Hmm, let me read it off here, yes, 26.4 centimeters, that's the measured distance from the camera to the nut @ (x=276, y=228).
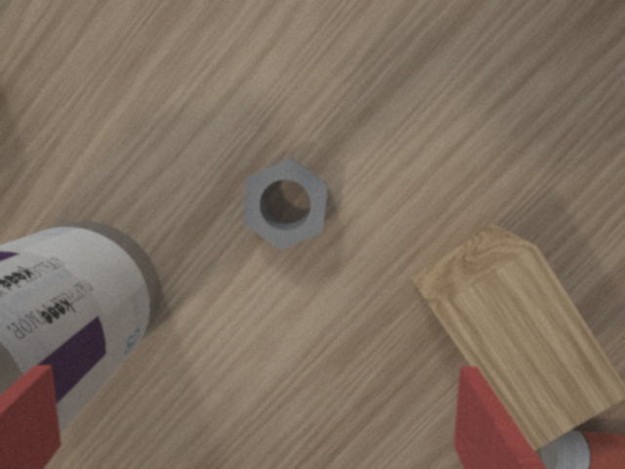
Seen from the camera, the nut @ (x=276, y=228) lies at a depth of 26.4 centimeters.
